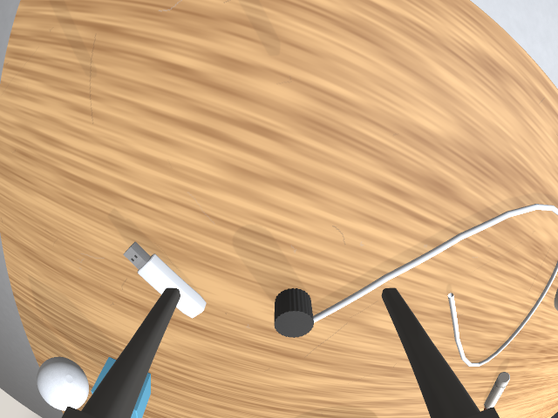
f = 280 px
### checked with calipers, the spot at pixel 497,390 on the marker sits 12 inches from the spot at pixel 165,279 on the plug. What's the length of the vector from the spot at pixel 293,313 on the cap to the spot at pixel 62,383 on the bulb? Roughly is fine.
7 inches

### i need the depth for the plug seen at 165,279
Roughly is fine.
5 inches

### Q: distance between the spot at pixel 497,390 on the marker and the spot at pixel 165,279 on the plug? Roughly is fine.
12 inches

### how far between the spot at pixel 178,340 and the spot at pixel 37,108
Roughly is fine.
6 inches

